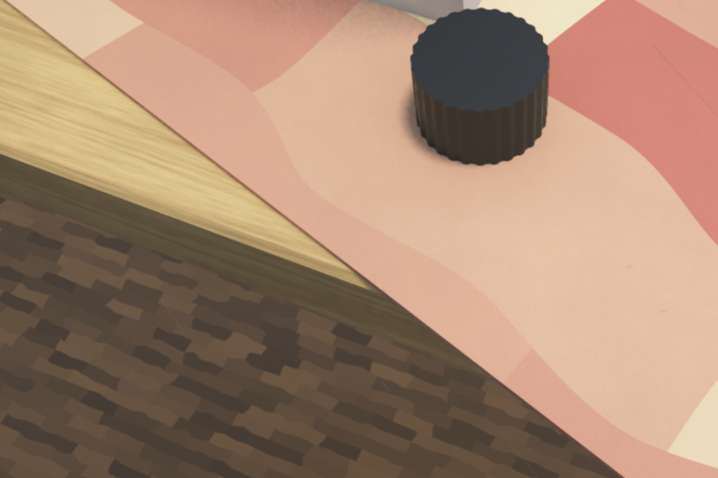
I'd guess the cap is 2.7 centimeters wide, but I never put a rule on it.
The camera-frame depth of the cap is 28.4 centimeters.
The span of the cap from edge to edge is 3.5 centimeters.
